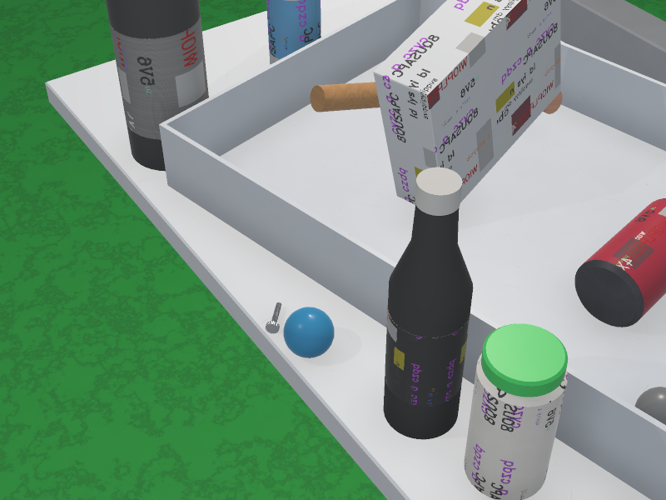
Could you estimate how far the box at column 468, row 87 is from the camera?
877 millimetres
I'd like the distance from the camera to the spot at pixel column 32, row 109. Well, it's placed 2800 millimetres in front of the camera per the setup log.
2800 millimetres
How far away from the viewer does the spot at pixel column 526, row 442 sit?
699 millimetres
